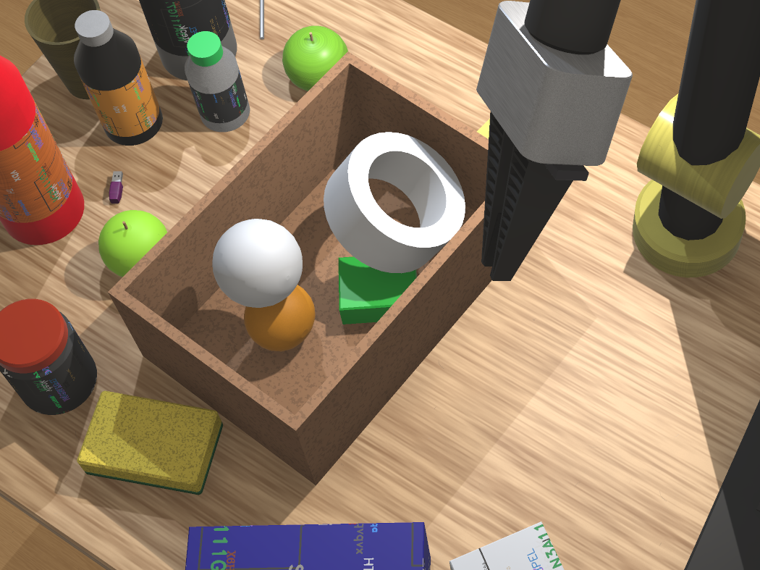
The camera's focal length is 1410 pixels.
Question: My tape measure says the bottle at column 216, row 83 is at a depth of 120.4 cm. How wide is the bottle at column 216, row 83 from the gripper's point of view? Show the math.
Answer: Depth ≈ 120.4 cm (your figure)
Opposite edges: (190, 89), (240, 73)
Apparent size = sqrt((240 - 190)^2 + (89 - 73)^2) = 52 px
Actual size = depth * apparent size / focal length = 120.4 * 52 / 1410 = 4.4 cm
